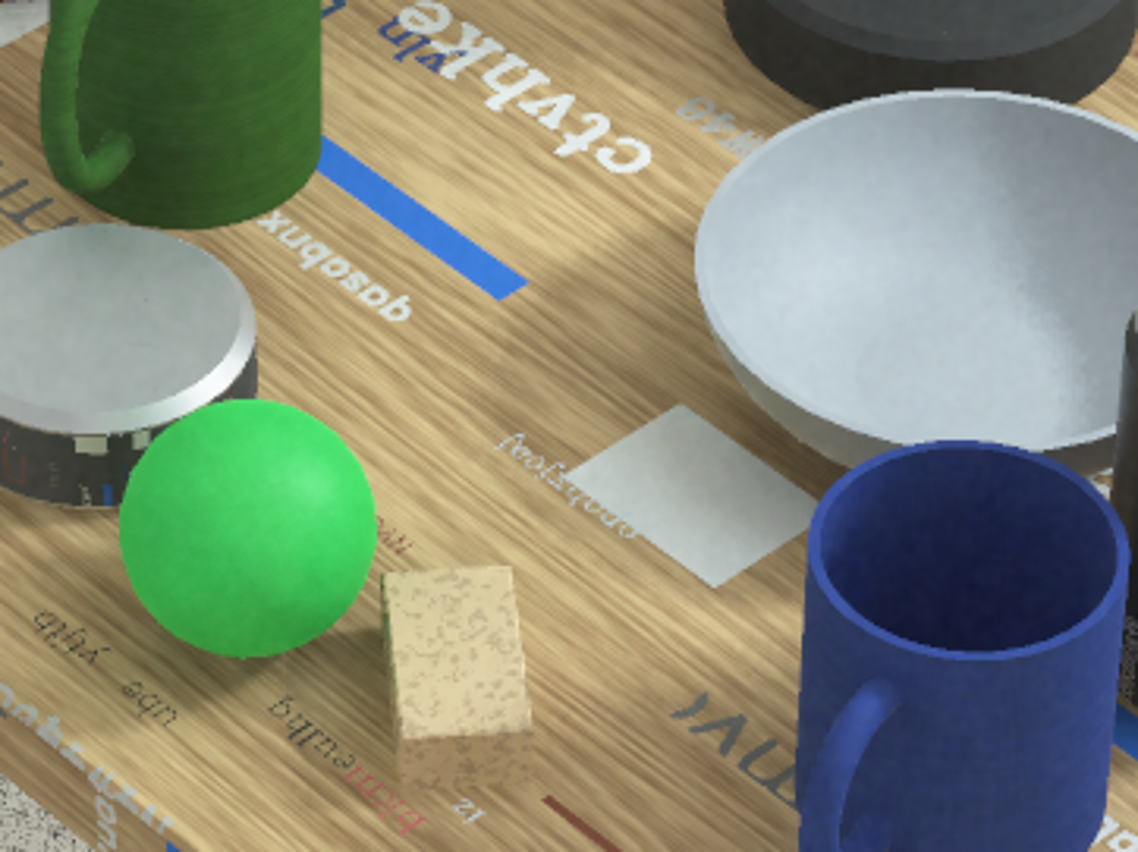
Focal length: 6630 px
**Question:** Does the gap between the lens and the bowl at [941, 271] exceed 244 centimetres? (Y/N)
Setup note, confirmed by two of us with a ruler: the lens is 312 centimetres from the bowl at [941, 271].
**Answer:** Y

